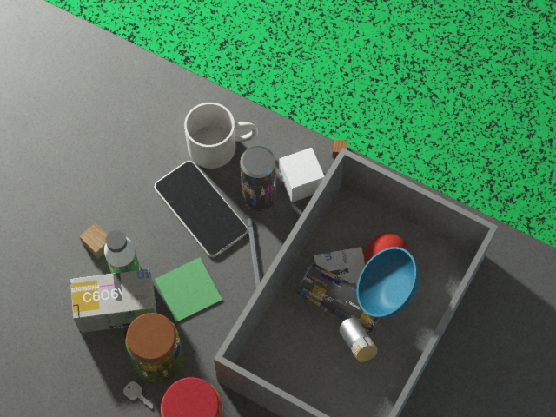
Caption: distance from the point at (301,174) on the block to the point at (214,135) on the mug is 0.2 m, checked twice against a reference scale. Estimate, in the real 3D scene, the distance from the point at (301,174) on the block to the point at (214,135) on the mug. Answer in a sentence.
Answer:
It's 0.2 m.
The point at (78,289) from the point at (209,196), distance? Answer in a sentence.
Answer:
I get 0.3 m.
